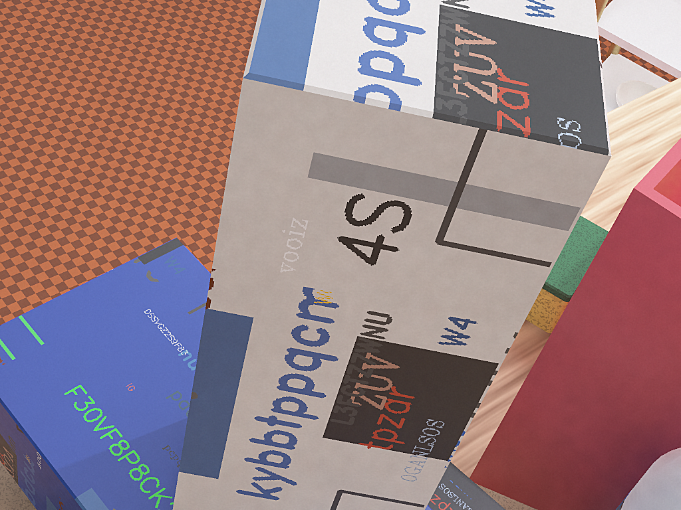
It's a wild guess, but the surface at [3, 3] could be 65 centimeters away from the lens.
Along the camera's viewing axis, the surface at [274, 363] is 25 centimeters out.
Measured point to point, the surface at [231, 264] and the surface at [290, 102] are 5 centimeters apart.
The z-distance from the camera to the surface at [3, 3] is 187 centimeters.
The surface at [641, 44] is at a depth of 173 centimeters.
